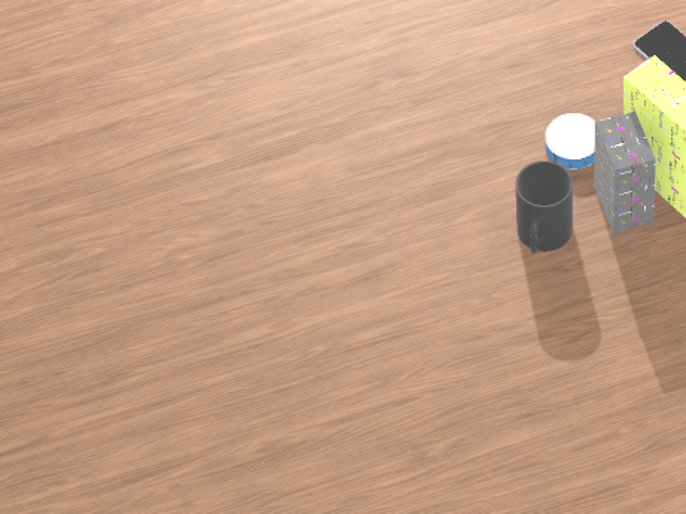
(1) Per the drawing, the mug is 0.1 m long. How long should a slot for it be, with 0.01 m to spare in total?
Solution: That comes to 0.11 m.
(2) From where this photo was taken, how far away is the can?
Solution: Along the camera's viewing axis, the can is 3.43 m out.
